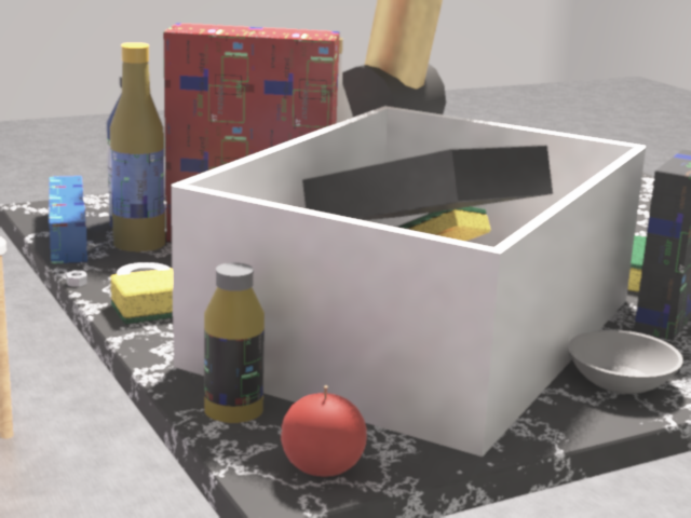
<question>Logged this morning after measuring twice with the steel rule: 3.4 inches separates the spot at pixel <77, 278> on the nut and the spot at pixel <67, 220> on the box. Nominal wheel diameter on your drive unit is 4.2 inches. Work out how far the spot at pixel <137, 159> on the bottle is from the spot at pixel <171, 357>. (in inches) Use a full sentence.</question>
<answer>Measured in 3D, the distance from the spot at pixel <137, 159> on the bottle to the spot at pixel <171, 357> is 12 inches.</answer>
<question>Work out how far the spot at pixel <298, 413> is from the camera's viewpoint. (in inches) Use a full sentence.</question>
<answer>Relative to the camera, the spot at pixel <298, 413> sits at a depth of 32.8 inches.</answer>
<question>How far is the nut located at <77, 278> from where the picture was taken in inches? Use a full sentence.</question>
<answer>The z-distance from the camera to the nut located at <77, 278> is 46.5 inches.</answer>
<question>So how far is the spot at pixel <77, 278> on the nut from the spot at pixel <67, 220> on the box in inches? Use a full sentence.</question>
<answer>Between the spot at pixel <77, 278> on the nut and the spot at pixel <67, 220> on the box, the distance is 3.4 inches.</answer>
